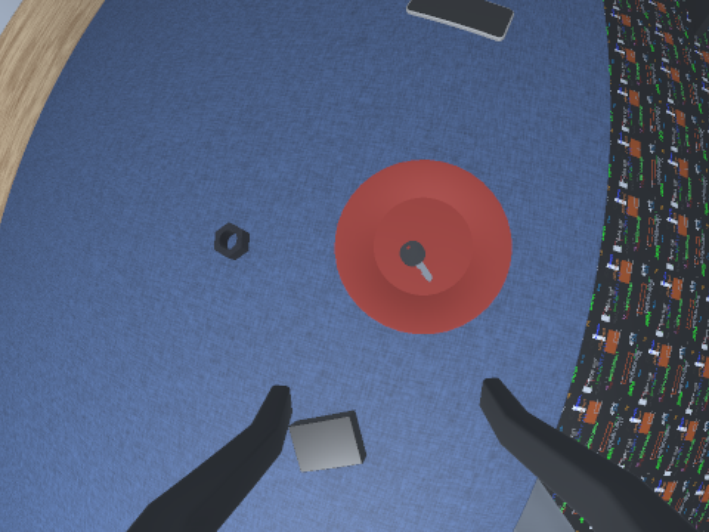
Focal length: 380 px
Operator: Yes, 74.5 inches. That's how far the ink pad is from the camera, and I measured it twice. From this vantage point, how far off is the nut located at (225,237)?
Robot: 17.8 inches
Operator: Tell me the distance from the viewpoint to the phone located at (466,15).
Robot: 17.4 inches
